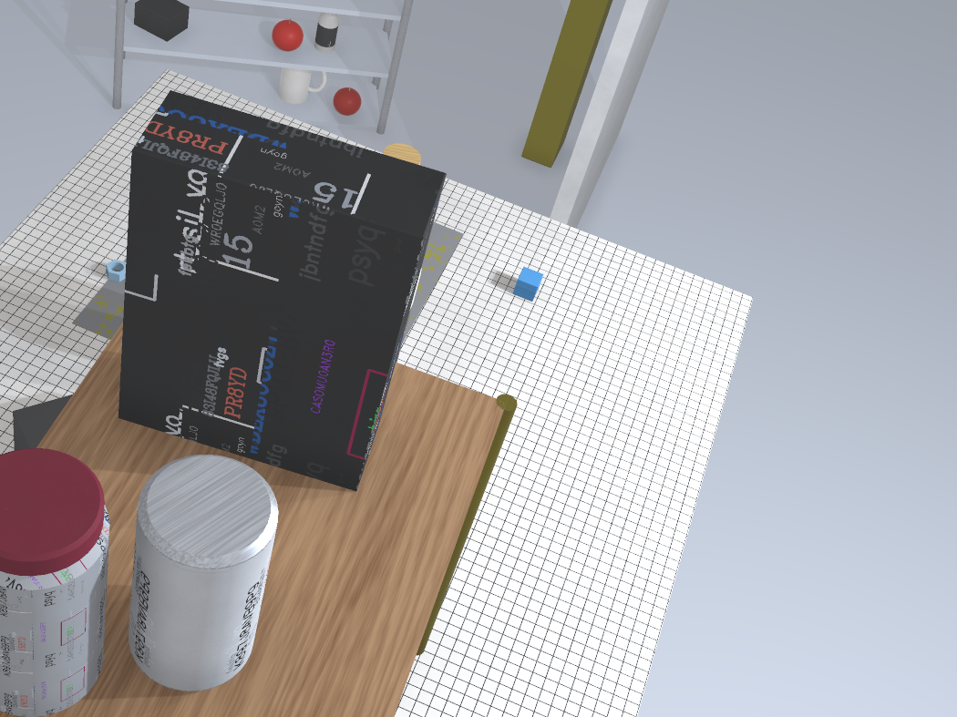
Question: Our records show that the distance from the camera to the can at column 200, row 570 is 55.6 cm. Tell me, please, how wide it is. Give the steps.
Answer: Depth ≈ 55.6 cm, as given
Opposite edges: (133, 568), (266, 577)
Size in pixels = √((266 − 133)² + (577 − 568)²) = 133 px
Focal length ≈ 1350 px
True size = depth × size in pixels / focal length = 55.6 × 133 / 1350 = 5.5 cm
